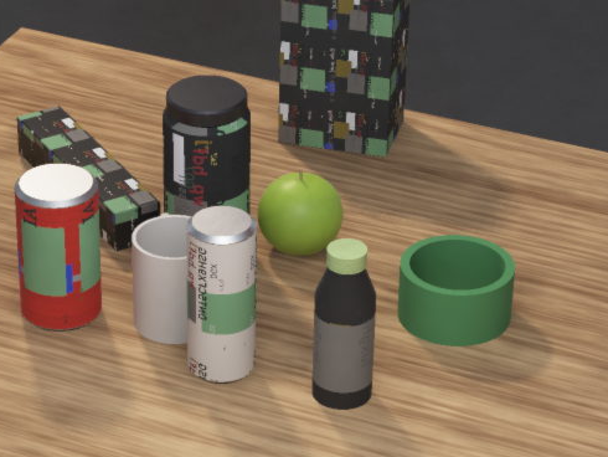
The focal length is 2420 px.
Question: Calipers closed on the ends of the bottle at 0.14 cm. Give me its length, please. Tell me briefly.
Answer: 0.14 cm can't be right. It looks like about 0.14 m.

